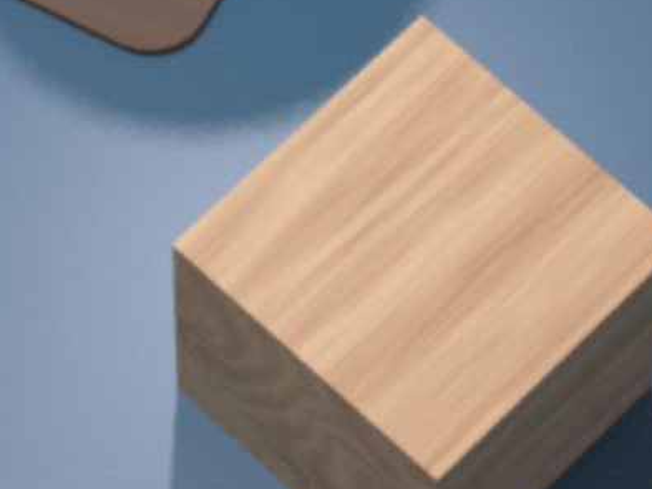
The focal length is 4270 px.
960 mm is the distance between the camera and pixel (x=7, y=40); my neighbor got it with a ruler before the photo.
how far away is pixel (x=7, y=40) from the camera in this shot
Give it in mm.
960 mm

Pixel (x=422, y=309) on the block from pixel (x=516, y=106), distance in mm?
~50 mm

